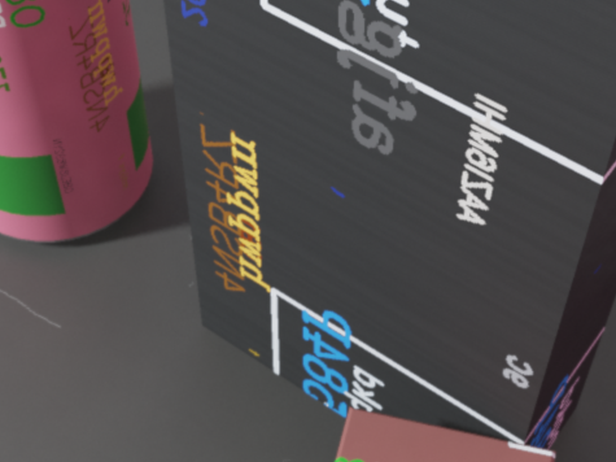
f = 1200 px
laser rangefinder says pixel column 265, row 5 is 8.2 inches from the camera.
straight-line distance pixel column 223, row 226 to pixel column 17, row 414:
2.9 inches
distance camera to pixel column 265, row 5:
8.2 inches
